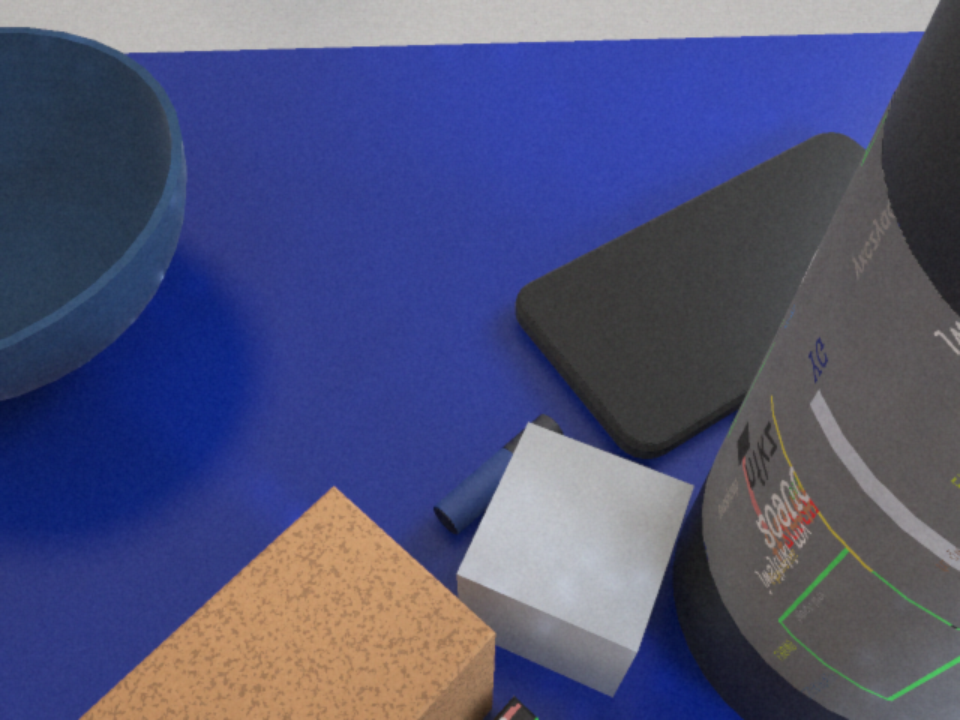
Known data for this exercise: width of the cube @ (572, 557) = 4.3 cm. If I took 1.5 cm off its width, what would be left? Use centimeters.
2.8 cm
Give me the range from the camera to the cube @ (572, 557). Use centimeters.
20.3 cm
